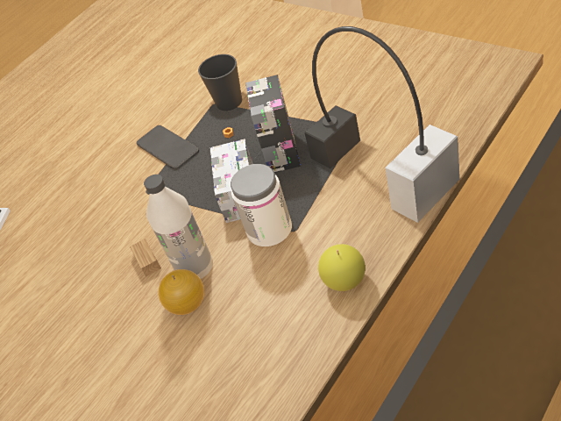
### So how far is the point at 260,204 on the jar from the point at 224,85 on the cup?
39.6 cm.

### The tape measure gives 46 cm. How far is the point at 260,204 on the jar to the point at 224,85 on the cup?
46 cm.

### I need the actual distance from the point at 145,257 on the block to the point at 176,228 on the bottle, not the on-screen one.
17.9 cm.

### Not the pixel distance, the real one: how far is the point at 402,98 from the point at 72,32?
108.5 cm.

